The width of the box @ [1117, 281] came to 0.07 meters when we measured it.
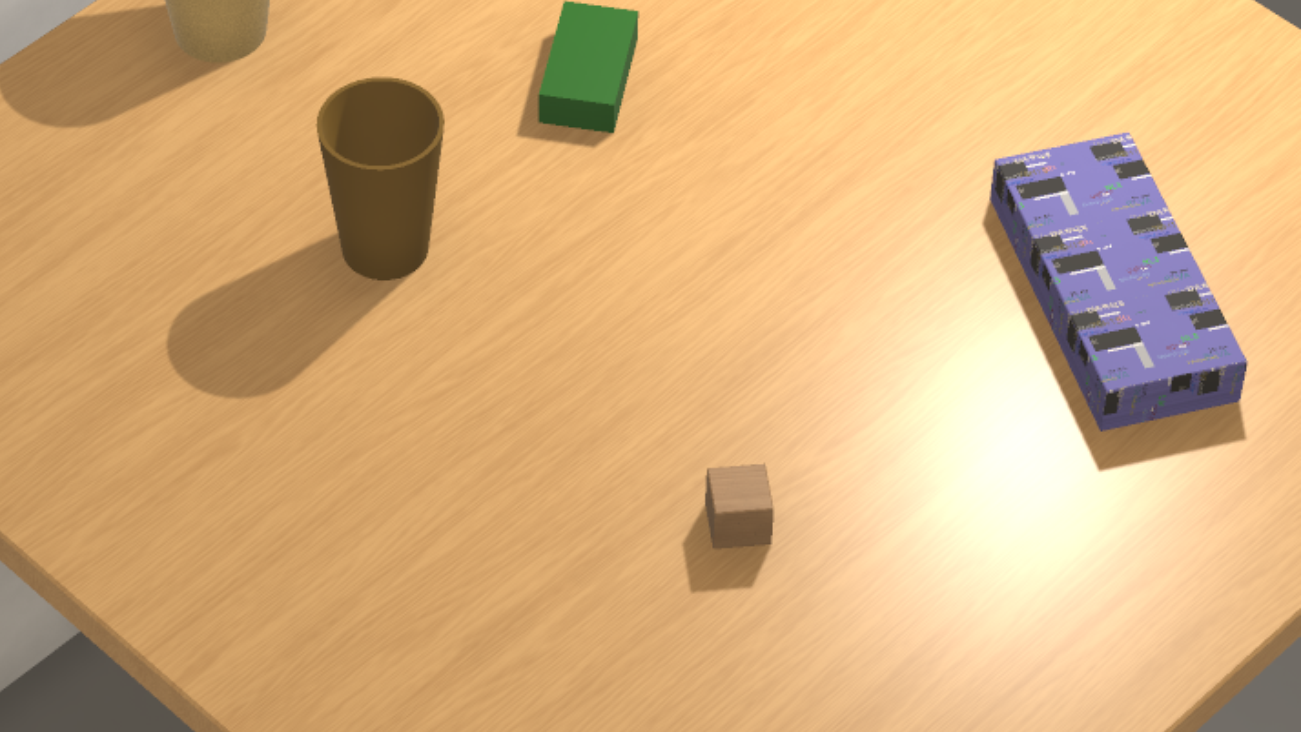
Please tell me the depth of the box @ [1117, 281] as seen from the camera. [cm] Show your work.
Real span ≈ 7.0 cm (as stated)
Opposite edges: (1046, 314), (1186, 247)
Apparent span = sqrt((1186 - 1046)^2 + (314 - 247)^2) = 155 px
Focal length ≈ 4120 px
Depth = focal length * real span / apparent span = 4120 * 7.0 / 155 = 186.1 cm
